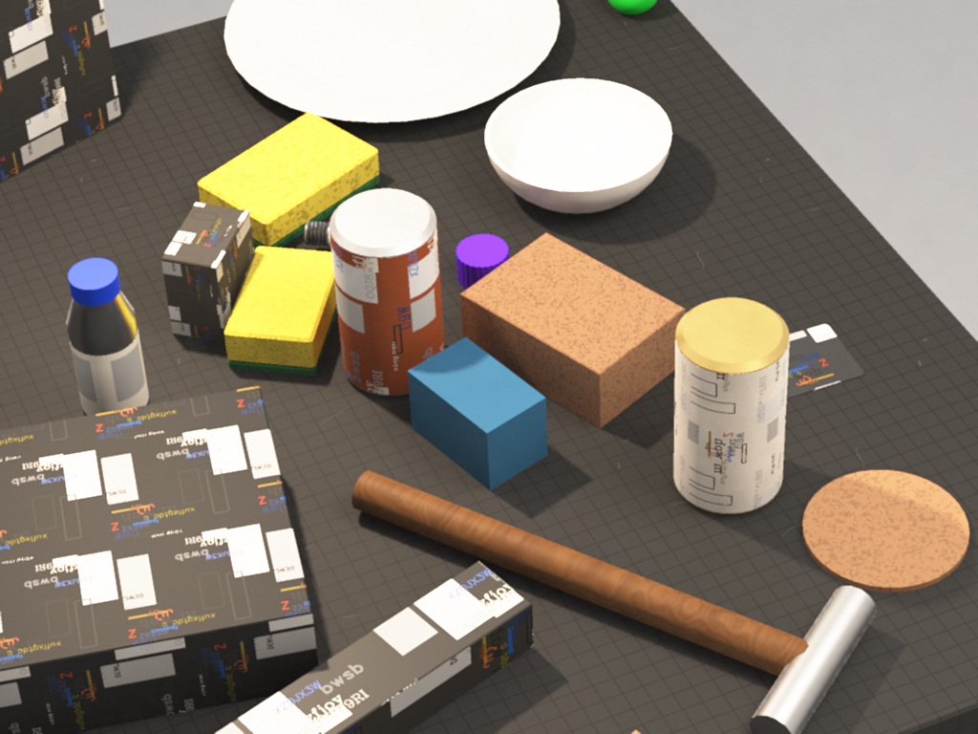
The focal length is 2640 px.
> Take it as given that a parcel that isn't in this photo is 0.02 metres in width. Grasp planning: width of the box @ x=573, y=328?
Roughly 0.09 metres
